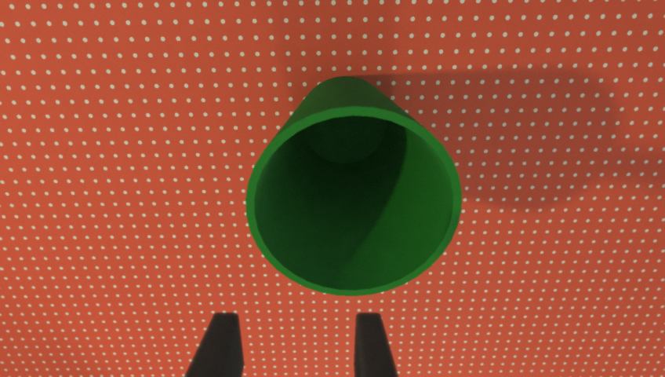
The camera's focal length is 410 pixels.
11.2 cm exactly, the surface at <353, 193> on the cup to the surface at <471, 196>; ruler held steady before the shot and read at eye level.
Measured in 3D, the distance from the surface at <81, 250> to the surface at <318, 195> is 22.8 cm.
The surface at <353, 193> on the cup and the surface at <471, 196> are 11.2 cm apart.
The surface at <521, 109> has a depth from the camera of 30.1 cm.
